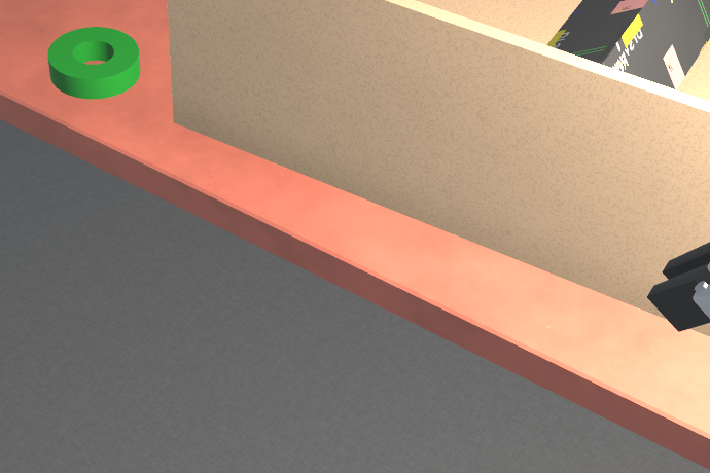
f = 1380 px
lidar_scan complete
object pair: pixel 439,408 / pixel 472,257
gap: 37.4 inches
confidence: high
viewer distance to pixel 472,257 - 43.9 inches
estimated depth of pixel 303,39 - 42.9 inches
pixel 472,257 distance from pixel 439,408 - 37.4 inches
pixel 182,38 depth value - 45.5 inches
